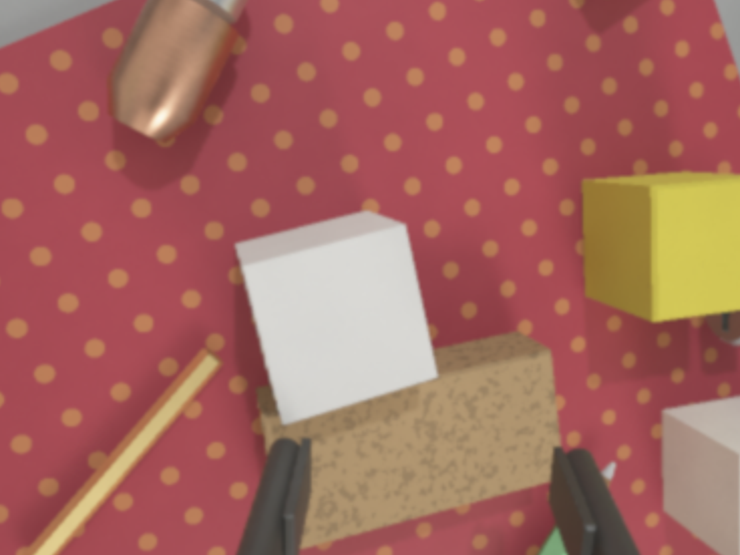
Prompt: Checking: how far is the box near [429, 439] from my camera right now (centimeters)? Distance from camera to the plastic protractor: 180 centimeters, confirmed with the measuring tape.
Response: The box near [429, 439] sits about 17.4 centimetres away.

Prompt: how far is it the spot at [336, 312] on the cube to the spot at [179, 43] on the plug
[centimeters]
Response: Roughly 6.5 centimetres in a straight line.

